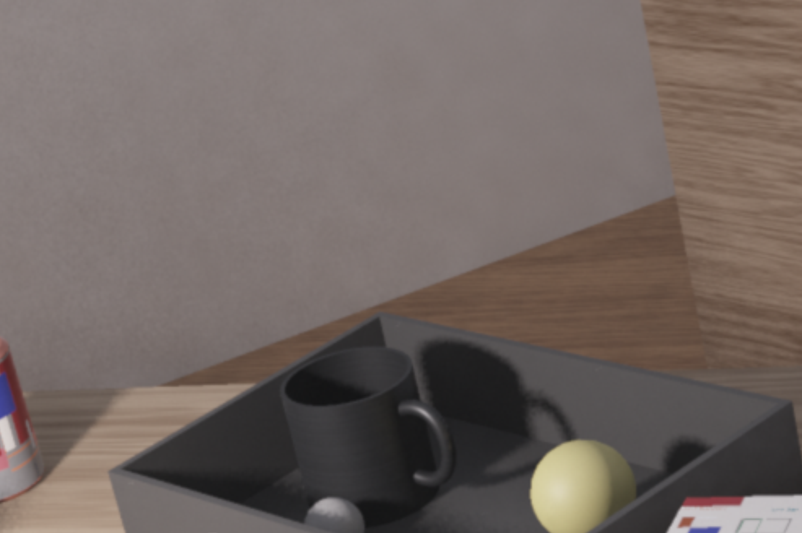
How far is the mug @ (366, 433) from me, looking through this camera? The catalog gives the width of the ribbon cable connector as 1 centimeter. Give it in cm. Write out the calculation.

Real span: about 10.2 cm
Edges: (297, 453), (441, 417)
Span in the image = sqrt((441 - 297)^2 + (453 - 417)^2) = 148 px
Focal length: about 3060 px
Distance from the camera = focal length * real span / span in the image = 3060 * 10.2 / 148 = 210.9 cm
